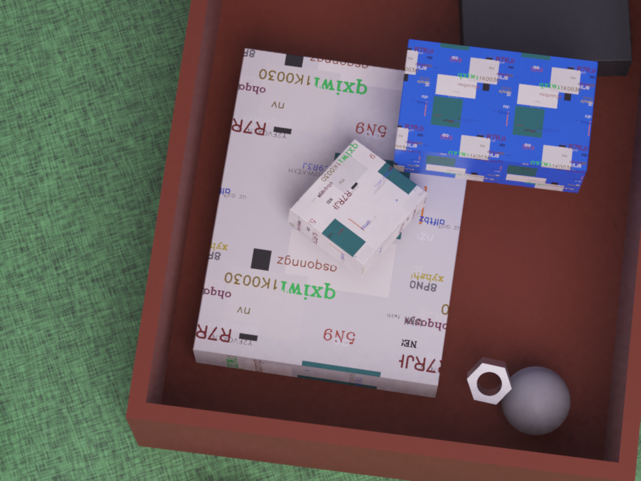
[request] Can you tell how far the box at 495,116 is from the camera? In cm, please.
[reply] about 180cm
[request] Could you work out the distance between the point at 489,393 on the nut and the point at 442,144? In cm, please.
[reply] about 21cm
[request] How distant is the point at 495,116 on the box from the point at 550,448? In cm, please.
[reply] about 28cm
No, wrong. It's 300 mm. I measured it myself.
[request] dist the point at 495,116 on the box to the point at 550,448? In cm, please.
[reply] 30cm
